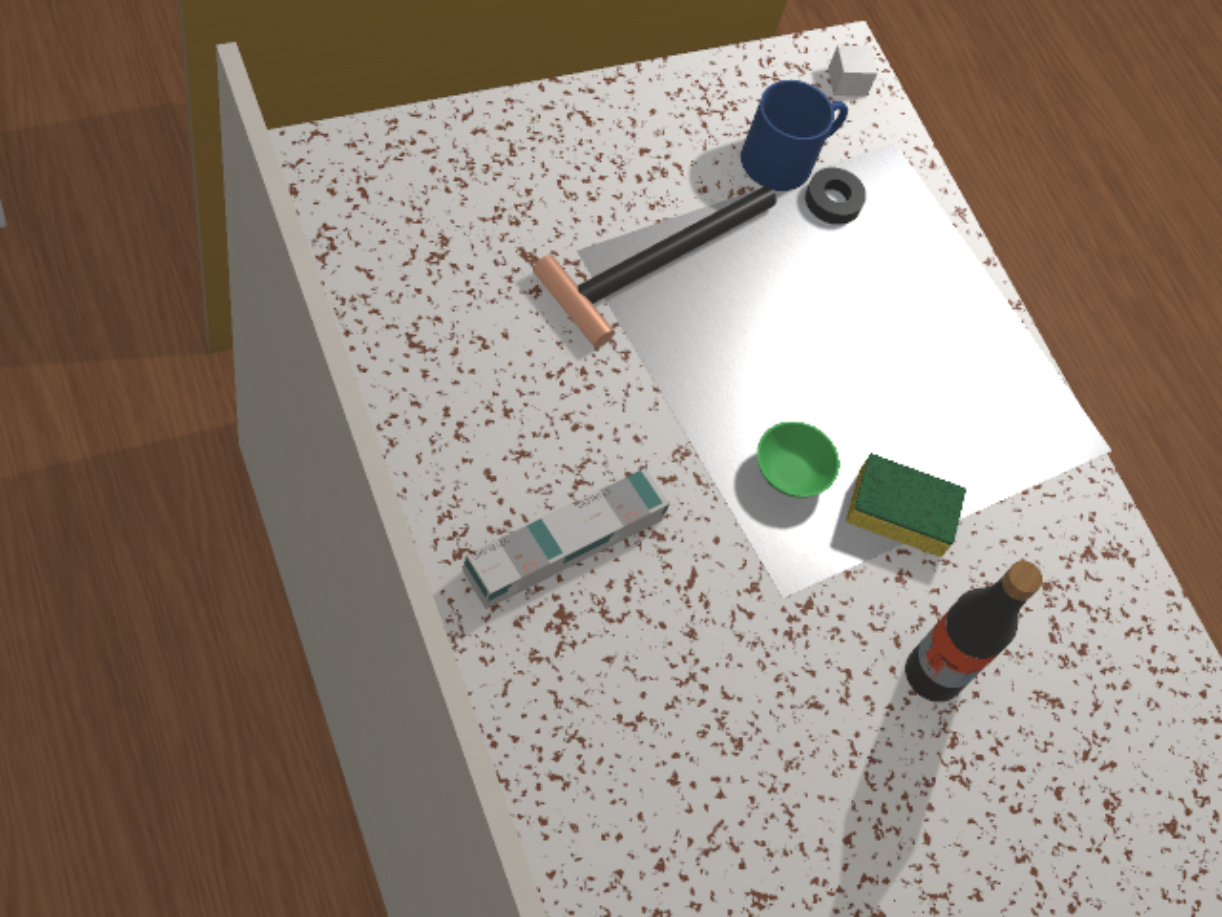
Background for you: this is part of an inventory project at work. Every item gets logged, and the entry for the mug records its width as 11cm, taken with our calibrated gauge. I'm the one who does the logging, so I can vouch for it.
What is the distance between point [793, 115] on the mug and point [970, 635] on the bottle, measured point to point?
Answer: 95cm
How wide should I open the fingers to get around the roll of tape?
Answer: 9cm
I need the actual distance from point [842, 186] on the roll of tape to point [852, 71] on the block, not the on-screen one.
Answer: 21cm
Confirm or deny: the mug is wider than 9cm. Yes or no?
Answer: yes
